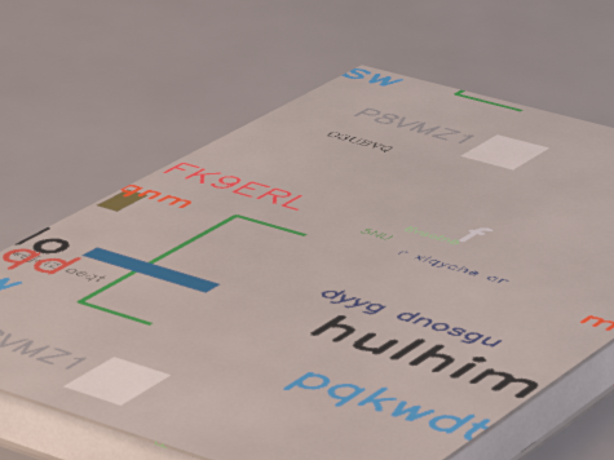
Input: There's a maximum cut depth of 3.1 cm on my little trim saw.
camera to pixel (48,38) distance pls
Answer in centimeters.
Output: It's 105.4 cm away.
